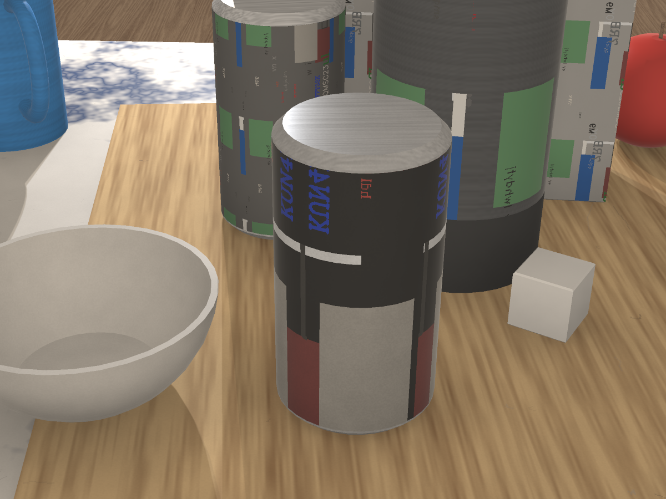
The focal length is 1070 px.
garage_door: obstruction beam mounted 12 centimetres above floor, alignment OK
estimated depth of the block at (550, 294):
47 centimetres
